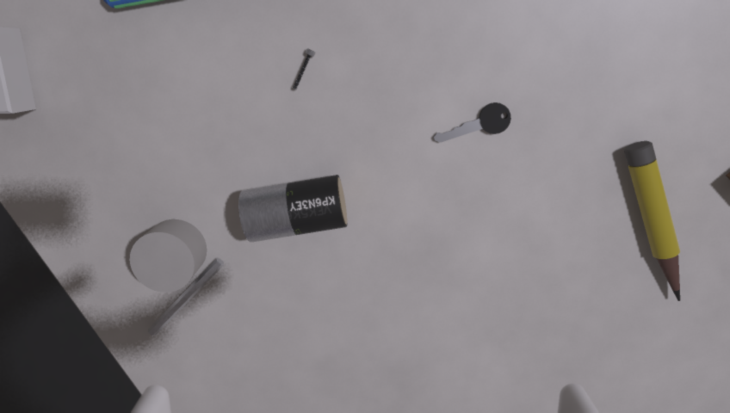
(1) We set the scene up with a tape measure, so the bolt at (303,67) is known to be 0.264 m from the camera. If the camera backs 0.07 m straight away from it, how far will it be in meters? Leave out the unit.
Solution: 0.334
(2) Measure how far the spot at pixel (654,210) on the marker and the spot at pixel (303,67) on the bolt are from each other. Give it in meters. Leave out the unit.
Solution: 0.189
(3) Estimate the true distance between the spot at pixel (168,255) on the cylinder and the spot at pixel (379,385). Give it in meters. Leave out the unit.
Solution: 0.141
